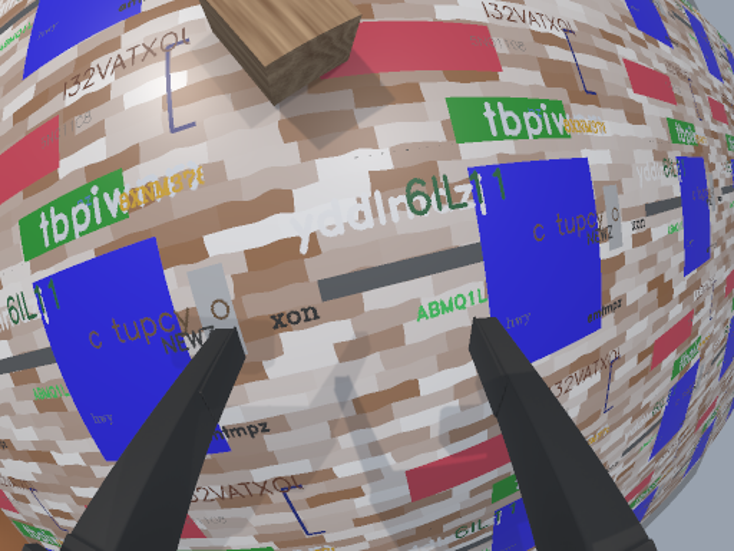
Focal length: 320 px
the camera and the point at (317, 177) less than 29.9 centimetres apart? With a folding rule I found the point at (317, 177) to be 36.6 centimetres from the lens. No.
